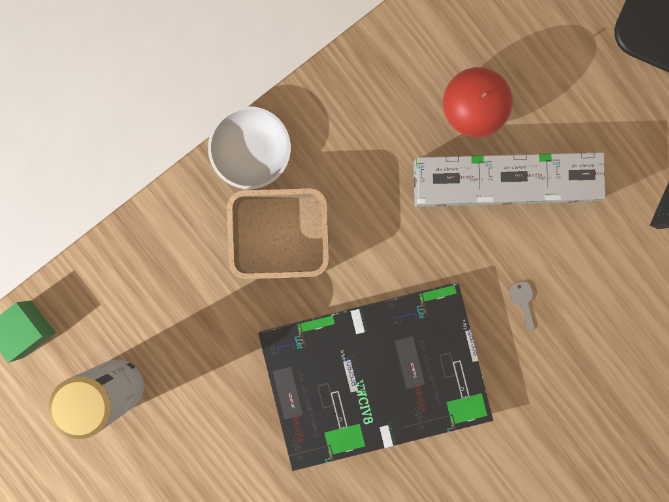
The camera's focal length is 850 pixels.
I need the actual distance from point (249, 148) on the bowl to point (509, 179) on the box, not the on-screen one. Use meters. around 0.258 metres
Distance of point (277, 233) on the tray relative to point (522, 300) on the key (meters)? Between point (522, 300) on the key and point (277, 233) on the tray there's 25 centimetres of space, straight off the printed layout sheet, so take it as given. 0.25 metres
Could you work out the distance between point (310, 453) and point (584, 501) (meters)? around 0.275 metres
